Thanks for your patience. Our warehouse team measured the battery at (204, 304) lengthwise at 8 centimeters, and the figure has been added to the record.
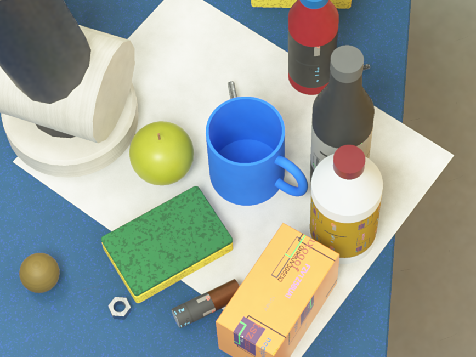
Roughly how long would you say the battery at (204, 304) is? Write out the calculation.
Real span ≈ 8.0 cm, as given
There's nothing to calculate: the length is 8.0 cm.
